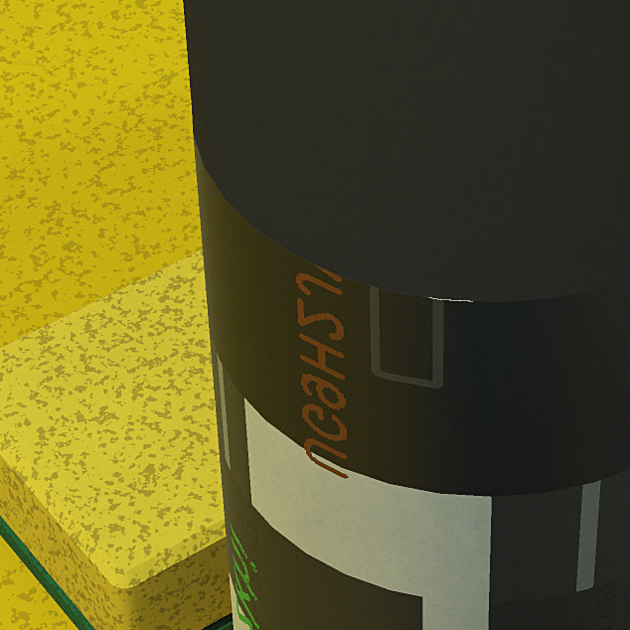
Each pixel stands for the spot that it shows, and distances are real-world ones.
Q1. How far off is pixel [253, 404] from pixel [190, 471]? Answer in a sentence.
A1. The direct distance between pixel [190, 471] and pixel [253, 404] works out to 11.1 cm.

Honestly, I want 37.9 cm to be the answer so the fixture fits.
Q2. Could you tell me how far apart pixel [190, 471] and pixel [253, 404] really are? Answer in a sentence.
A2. As the crow flies, pixel [190, 471] to pixel [253, 404] is 11.1 cm.

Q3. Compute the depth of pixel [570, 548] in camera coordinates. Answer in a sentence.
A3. Measured from the camera, pixel [570, 548] is 33.3 cm away.

